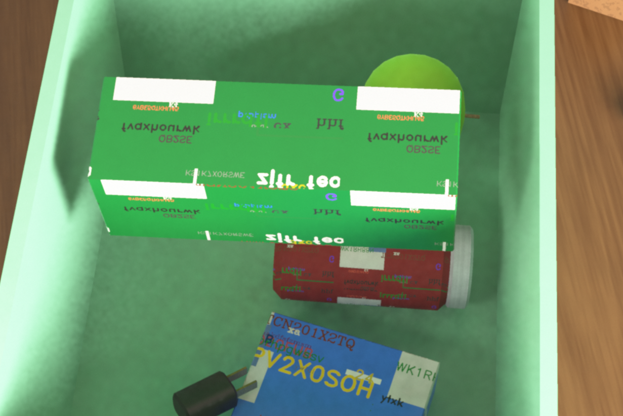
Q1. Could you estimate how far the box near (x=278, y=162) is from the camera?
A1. 89.6 centimeters.

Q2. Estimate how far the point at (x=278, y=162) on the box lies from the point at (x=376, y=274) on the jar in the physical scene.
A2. 17.4 centimeters.

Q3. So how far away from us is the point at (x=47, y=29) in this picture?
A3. 121.8 centimeters.

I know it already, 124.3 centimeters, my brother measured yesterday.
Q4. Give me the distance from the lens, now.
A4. 124.3 centimeters.

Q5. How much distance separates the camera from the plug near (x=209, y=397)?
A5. 100 centimeters.

